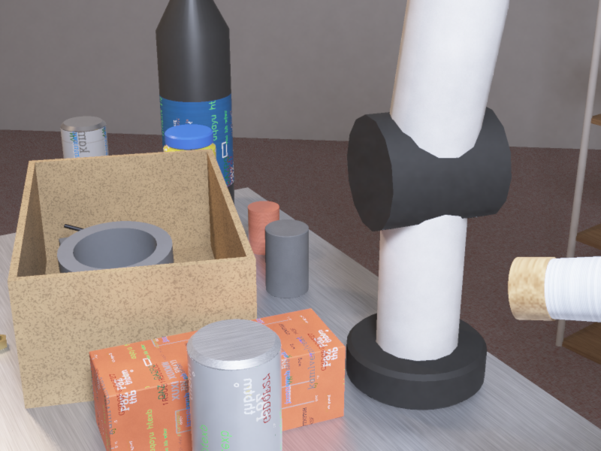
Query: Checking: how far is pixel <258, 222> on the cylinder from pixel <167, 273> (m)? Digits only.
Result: 0.299
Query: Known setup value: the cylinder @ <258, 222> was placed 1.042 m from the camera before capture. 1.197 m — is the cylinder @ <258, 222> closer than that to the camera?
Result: Yes
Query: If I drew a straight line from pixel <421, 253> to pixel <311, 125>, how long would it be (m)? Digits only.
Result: 3.192
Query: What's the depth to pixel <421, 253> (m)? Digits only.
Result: 0.739
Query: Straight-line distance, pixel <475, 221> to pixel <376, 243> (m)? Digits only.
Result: 0.391
